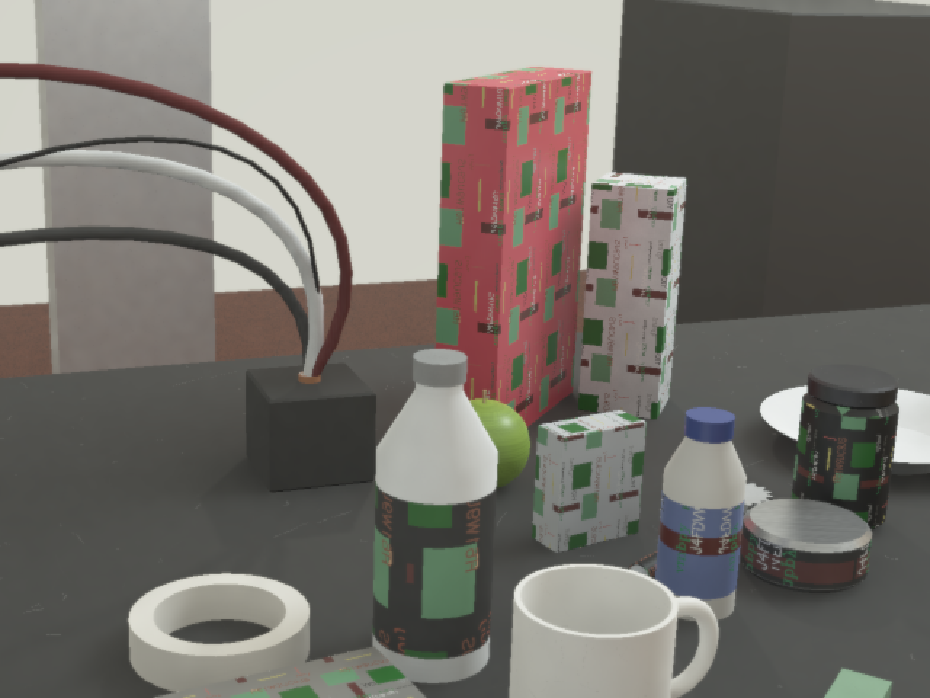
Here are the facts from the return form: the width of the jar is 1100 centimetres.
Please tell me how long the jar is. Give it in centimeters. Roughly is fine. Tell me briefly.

About 10 centimetres.

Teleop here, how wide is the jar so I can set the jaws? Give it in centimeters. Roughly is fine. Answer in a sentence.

About 7 centimetres, going by the photo. Is 1100 centimetres a typo?

